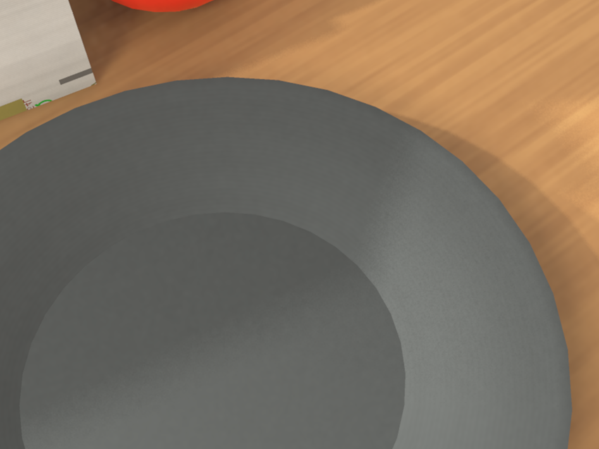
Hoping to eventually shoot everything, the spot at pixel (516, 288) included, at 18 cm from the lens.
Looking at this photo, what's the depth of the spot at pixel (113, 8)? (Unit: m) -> 0.298 meters
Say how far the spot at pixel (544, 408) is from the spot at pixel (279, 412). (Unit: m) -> 0.065 meters
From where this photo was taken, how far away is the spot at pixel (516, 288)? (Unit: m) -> 0.217 meters
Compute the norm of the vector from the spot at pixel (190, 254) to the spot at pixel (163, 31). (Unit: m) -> 0.091 meters
